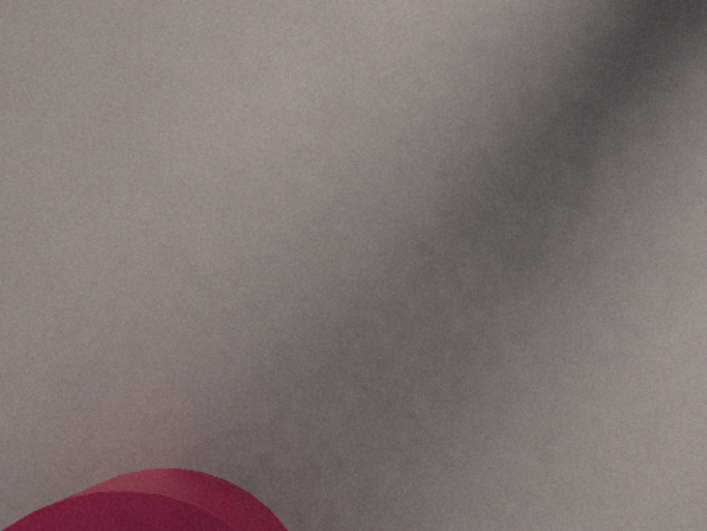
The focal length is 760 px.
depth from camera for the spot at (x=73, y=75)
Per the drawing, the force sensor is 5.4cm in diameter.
27.6cm
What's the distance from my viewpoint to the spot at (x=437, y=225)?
26.7cm
